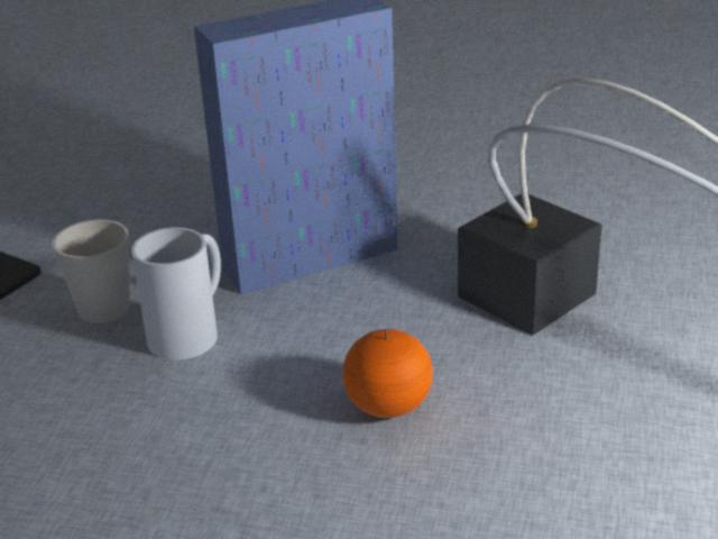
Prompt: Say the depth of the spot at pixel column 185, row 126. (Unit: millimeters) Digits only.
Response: 1589

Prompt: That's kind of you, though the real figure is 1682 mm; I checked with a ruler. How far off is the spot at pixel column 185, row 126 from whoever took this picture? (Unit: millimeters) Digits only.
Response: 1682

